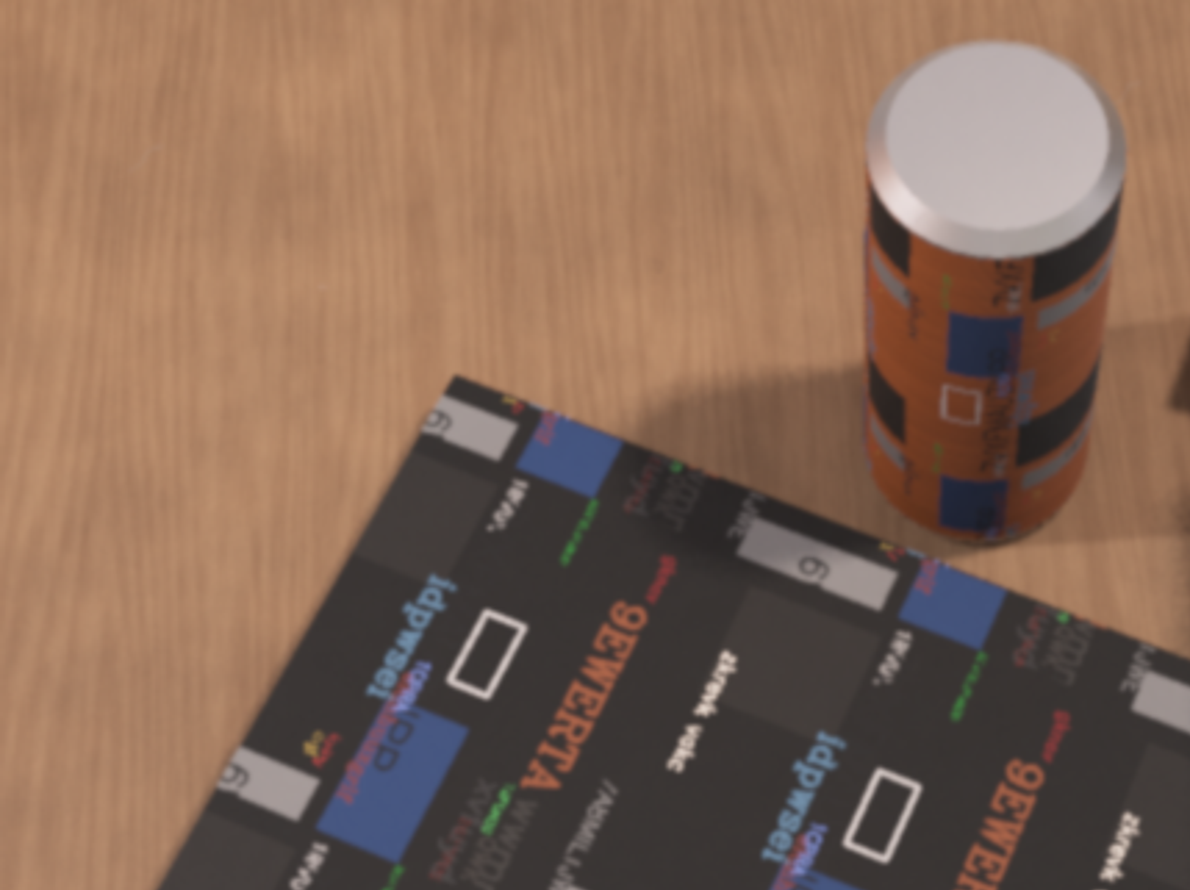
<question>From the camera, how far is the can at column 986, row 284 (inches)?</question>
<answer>about 25.1 inches</answer>
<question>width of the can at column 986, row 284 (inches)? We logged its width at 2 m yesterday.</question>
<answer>It looks closer to 2 inches, so I'd double-check that 2 m.</answer>
